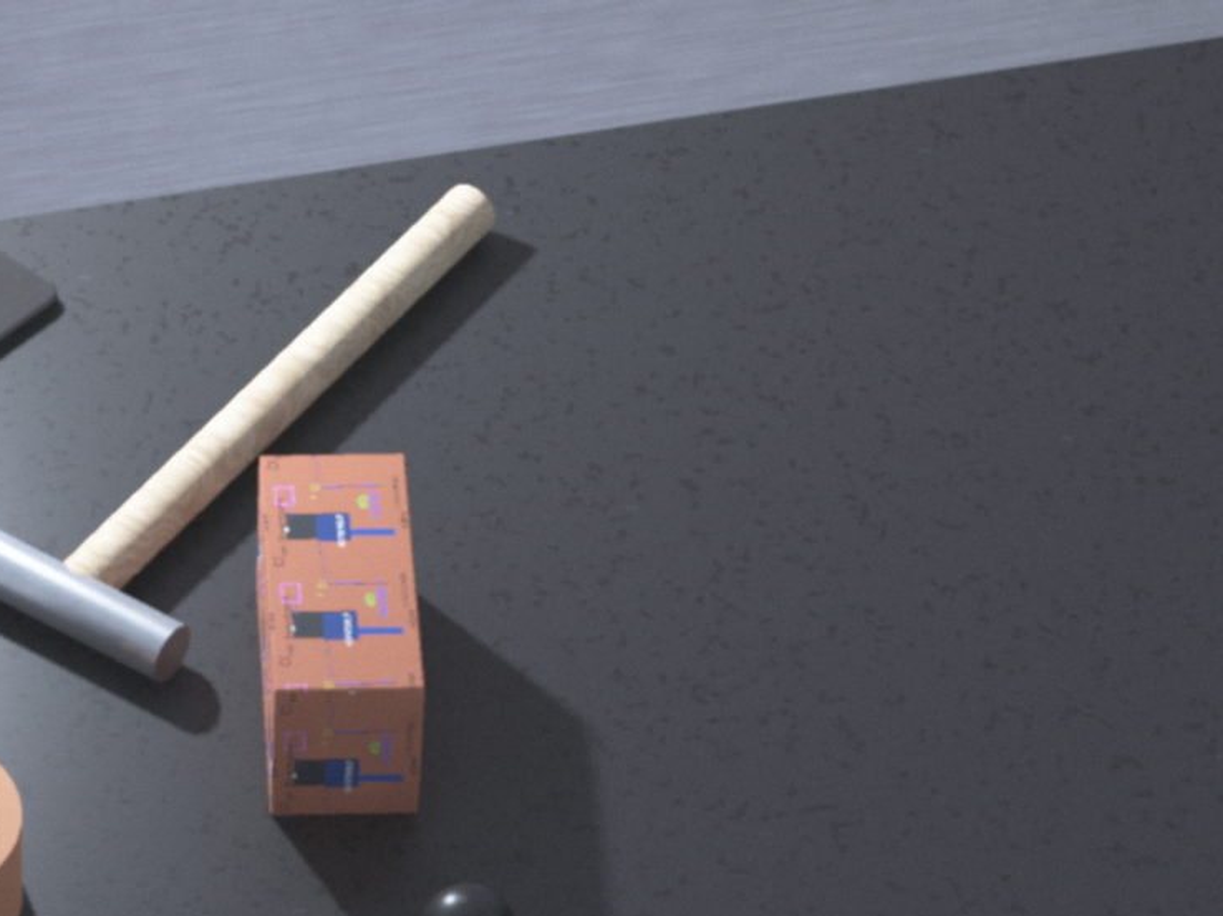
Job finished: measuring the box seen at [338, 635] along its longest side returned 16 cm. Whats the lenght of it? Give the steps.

Physical size = 16.0 cm (given)
No estimate is needed, so the answer is 16.0 cm.
